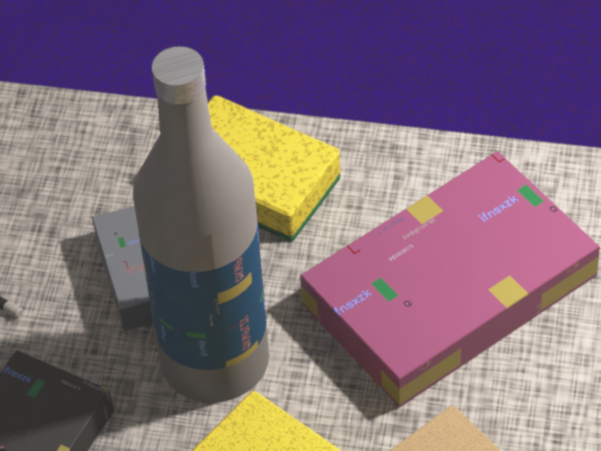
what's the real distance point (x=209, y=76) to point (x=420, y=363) 150 cm.
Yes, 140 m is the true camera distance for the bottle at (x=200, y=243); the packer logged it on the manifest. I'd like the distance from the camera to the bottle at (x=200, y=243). About 136 cm, going by the photo. Is 140 m a typo?
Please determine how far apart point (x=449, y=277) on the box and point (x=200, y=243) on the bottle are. 23 cm.
